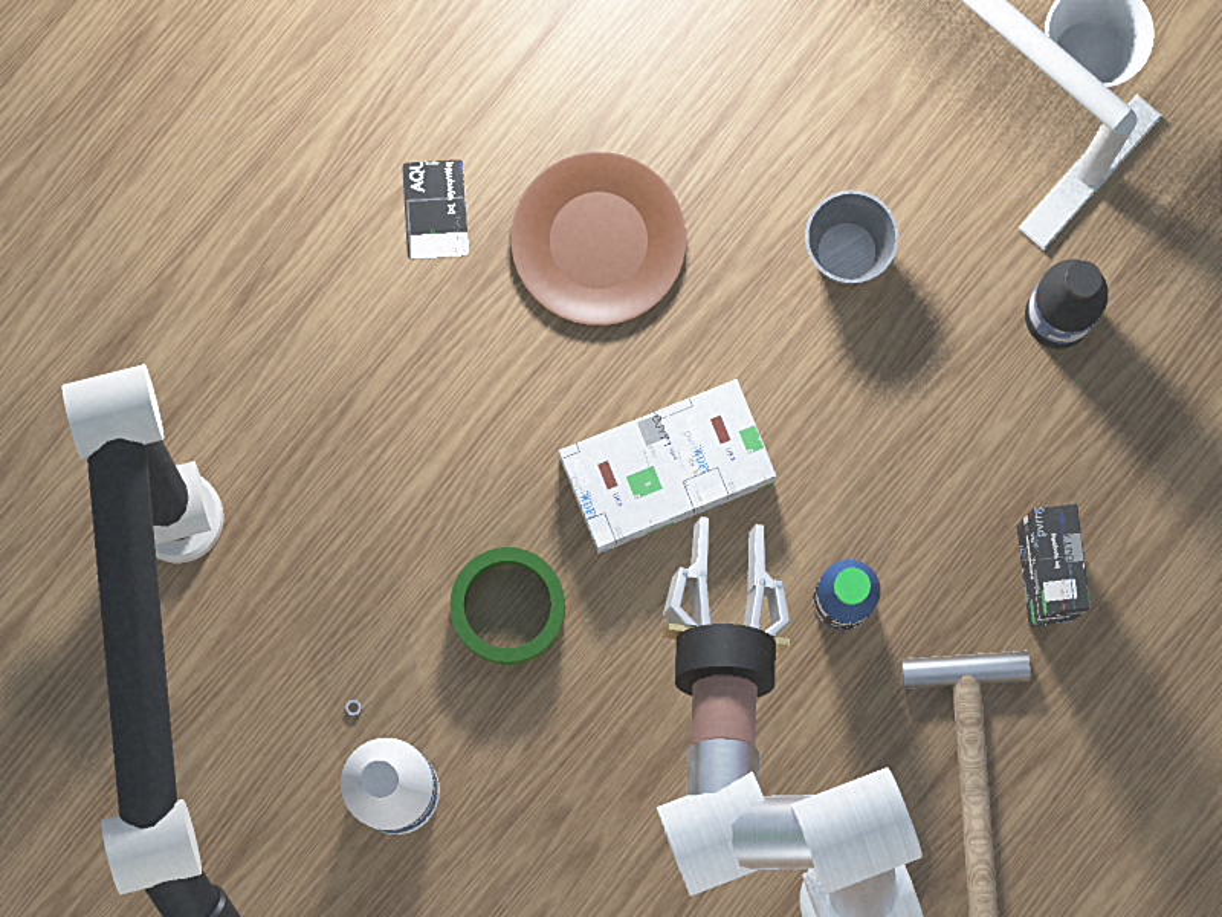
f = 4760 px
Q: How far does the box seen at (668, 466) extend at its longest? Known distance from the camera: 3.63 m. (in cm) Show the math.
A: Distance from the camera ≈ 363.0 cm (as stated)
Endpoints: (577, 502), (757, 430)
Size in pixels = √((757 - 577)² + (502 - 430)²) = 194 px
Real size = distance from the camera · size in pixels / focal length = 363.0 · 194 / 4760 = 14.8 cm
